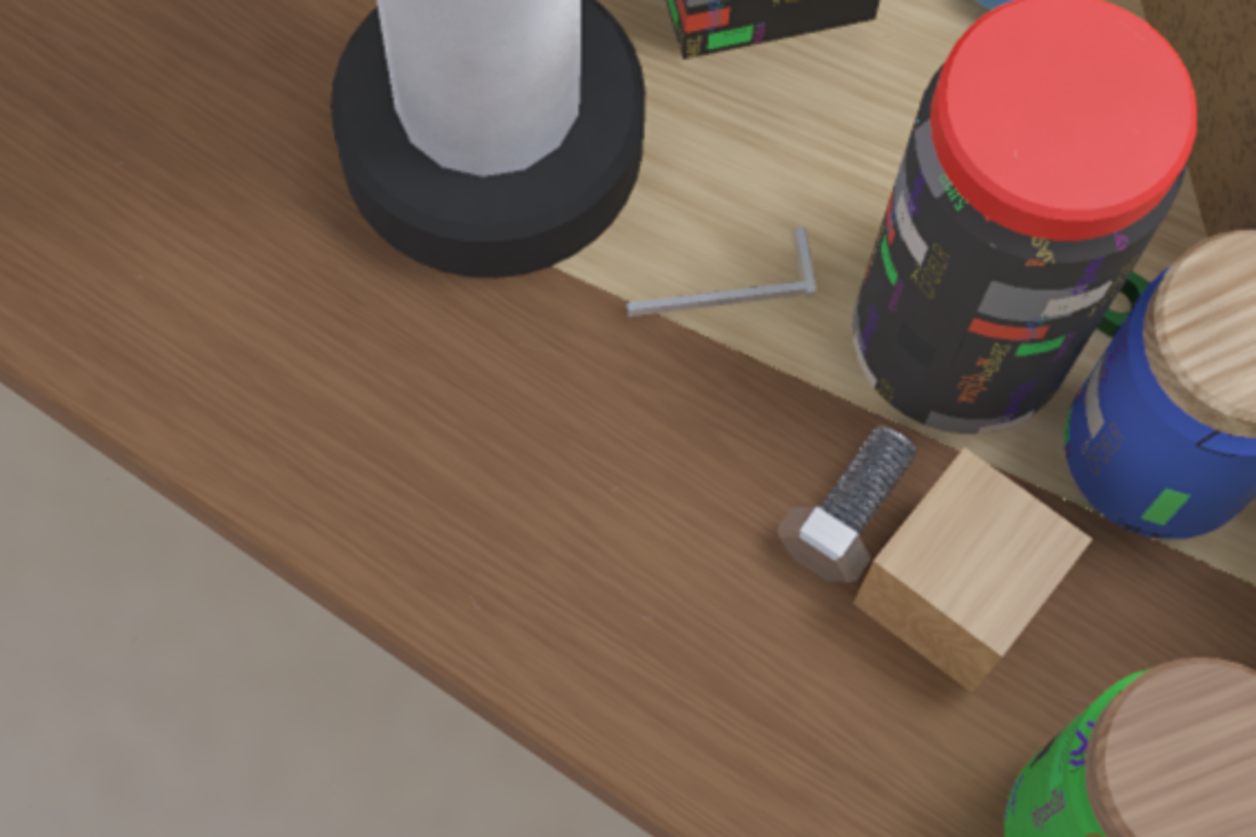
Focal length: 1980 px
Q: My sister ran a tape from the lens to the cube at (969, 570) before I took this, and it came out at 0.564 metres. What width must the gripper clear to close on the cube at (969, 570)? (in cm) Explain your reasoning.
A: Distance from the camera ≈ 56.4 cm (given)
Edge pixels: (907, 521), (1032, 616)
Span in the image = √((1032 - 907)² + (616 - 521)²) = 157 px
True span = distance from the camera × span in the image / focal length = 56.4 × 157 / 1980 = 4.5 cm
